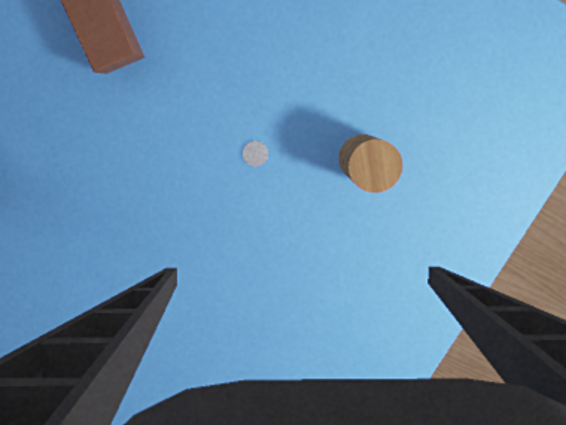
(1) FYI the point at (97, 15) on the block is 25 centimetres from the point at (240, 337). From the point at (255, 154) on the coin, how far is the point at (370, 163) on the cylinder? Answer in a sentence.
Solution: The straight-line distance between the point at (255, 154) on the coin and the point at (370, 163) on the cylinder is 8.4 centimetres.
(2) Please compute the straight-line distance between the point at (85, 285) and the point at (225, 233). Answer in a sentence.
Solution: In the real scene, the point at (85, 285) and the point at (225, 233) are separated by 11.2 centimetres, point to point.
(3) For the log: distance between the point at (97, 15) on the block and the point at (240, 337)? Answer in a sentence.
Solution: Taking depth into account, the point at (97, 15) on the block and the point at (240, 337) are 25 centimetres apart.
